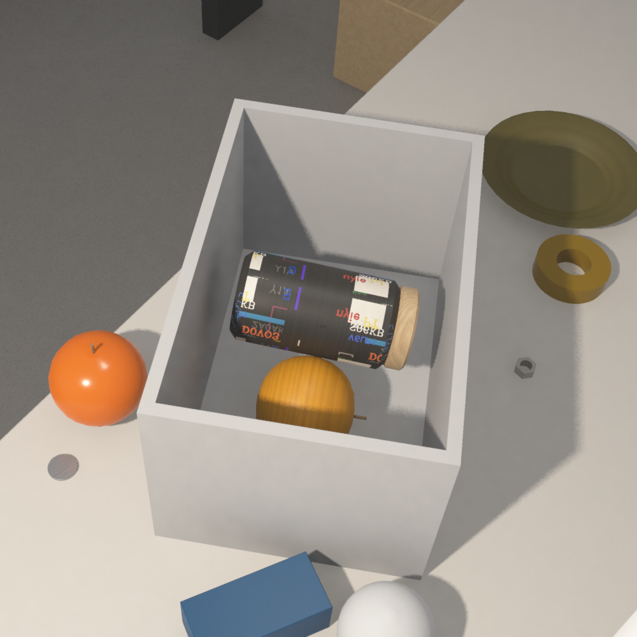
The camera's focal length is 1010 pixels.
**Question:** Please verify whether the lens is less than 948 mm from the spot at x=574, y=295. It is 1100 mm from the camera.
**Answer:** No

